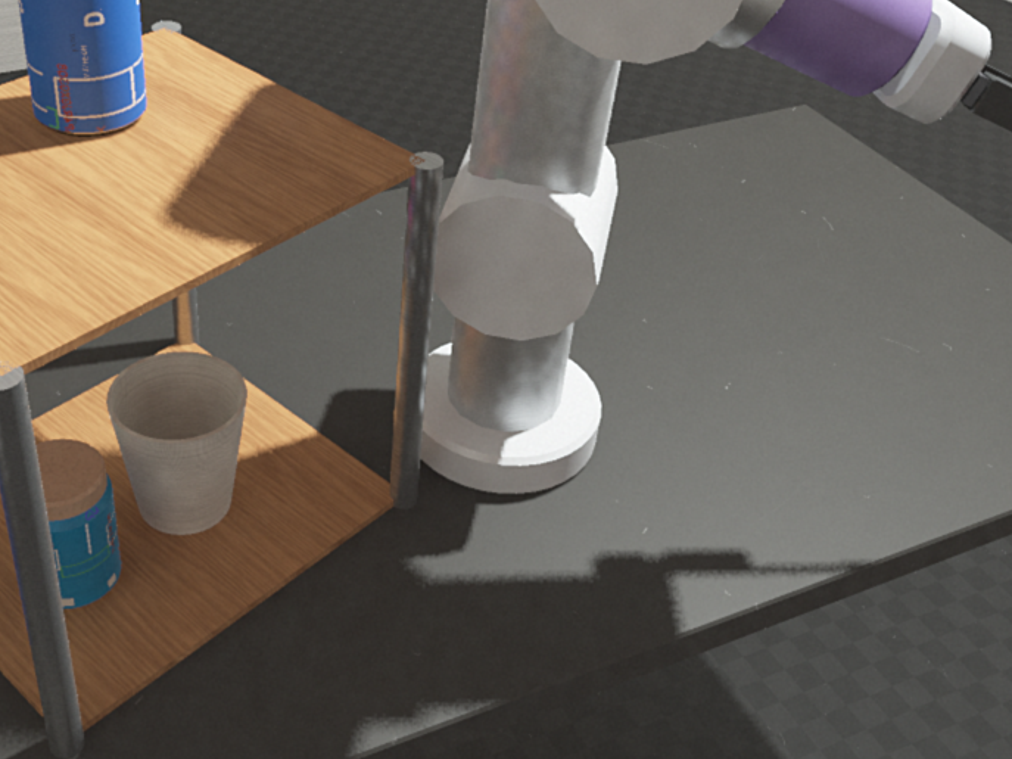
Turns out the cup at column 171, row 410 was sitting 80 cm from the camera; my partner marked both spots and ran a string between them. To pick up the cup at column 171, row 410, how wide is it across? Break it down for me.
Distance ≈ 80.0 cm (given)
Endpoints: (125, 460), (242, 422)
Size in pixels = sqrt((242 - 125)^2 + (460 - 422)^2) = 123 px
Focal length ≈ 1270 px
Actual size = distance * size in pixels / focal length = 80.0 * 123 / 1270 = 7.7 cm
